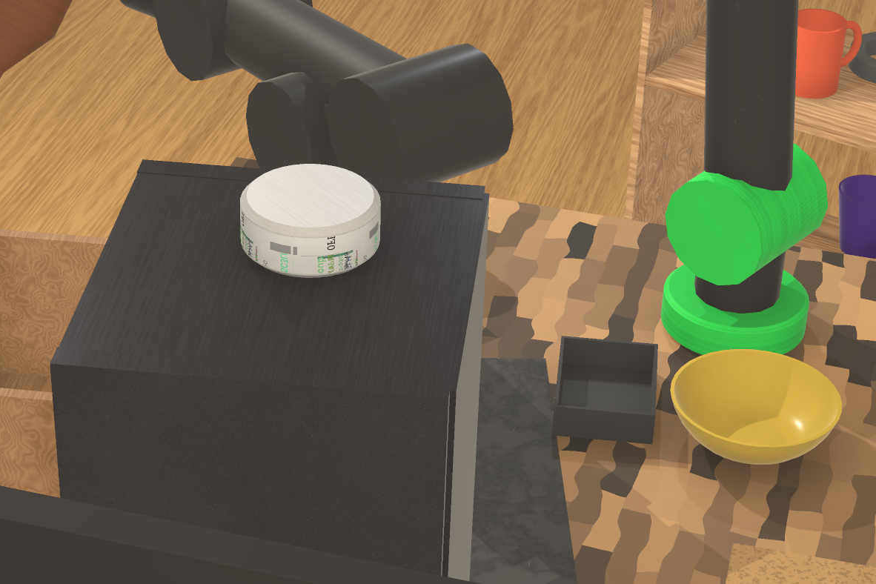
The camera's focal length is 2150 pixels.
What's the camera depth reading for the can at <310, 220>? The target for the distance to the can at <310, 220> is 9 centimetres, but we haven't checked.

127 centimetres.

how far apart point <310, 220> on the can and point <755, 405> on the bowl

60 centimetres.

